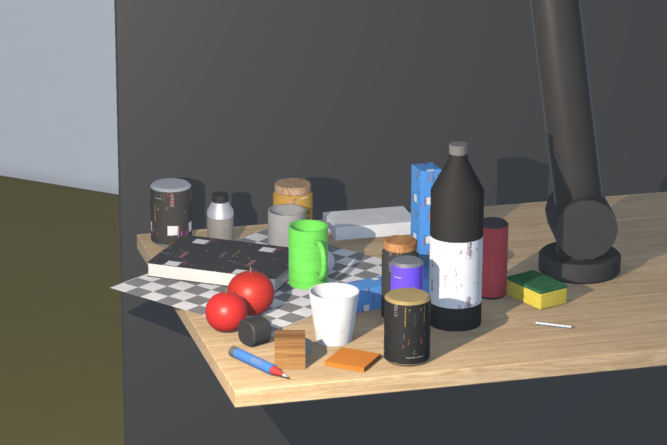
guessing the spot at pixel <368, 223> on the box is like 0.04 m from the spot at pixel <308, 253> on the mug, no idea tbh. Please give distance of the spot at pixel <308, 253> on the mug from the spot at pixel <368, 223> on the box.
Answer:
0.31 m
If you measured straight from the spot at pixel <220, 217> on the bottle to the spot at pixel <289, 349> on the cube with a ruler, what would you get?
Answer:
0.59 m
